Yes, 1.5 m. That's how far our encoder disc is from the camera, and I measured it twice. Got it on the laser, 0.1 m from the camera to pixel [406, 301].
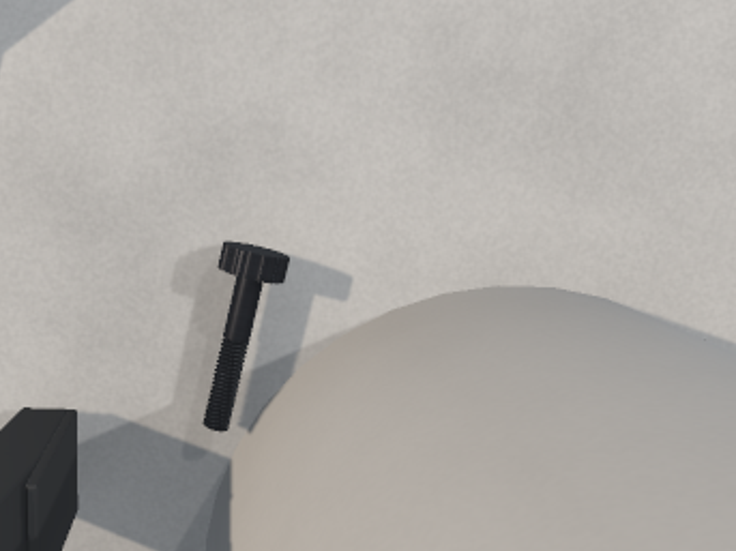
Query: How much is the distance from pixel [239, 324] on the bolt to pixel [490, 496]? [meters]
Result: 0.044
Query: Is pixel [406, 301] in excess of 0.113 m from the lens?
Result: No
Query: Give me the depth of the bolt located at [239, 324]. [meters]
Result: 0.092
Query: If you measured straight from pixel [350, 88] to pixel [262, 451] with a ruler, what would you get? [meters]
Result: 0.039
